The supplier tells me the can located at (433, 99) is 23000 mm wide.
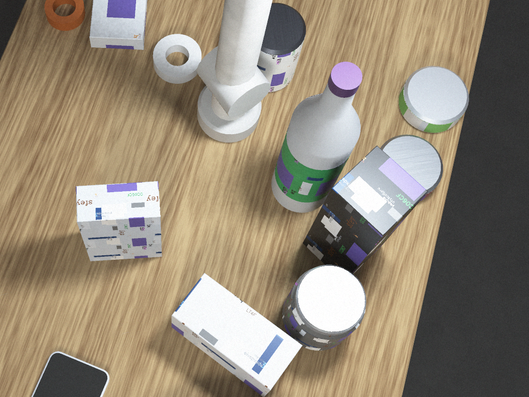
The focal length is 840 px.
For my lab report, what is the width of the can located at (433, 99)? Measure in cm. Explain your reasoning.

23000 mm can't be right, so I'll go by the picture.
Distance ~ 108.8 cm
Endpoints: (406, 81), (460, 117)
Span in pixels = sqrt((460 - 406)**2 + (117 - 81)**2) = 65 px
Actual span = distance * span in pixels / focal length = 108.8 * 65 / 840 = 8.4 cm
